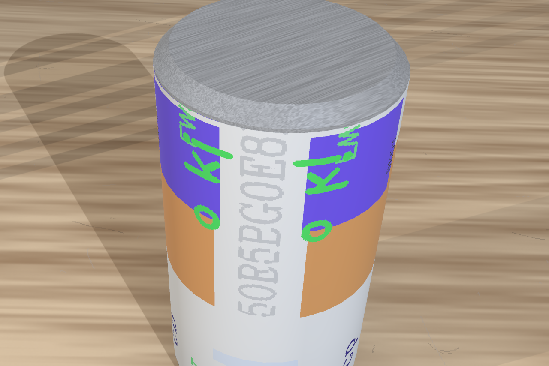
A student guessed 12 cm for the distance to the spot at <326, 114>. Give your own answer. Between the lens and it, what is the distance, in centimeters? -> Around 15.7 cm.
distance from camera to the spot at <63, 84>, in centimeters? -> Around 38.6 cm.
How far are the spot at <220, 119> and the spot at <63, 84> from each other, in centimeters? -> Around 25.4 cm.
